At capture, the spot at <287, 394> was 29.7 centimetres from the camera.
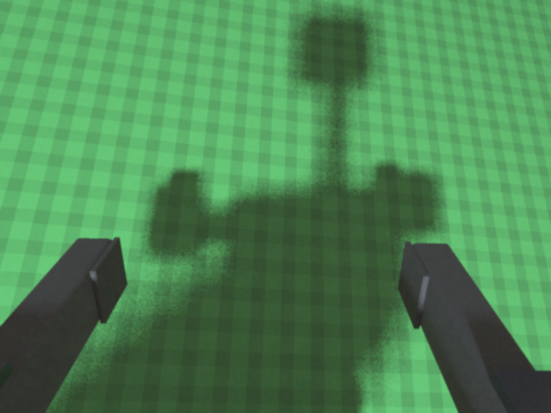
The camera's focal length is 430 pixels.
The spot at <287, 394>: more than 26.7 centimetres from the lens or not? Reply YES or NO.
YES.

